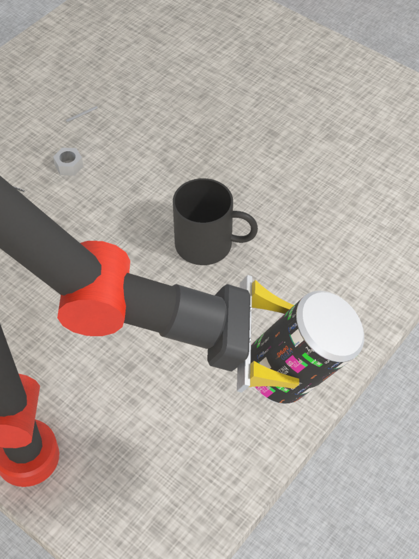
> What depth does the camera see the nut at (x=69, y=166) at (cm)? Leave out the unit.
136.7
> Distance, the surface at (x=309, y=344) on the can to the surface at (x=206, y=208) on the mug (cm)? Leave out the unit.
52
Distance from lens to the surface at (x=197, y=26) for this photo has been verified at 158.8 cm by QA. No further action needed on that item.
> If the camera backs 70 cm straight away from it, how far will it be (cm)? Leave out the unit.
228.8
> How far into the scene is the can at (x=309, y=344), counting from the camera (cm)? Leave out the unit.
82
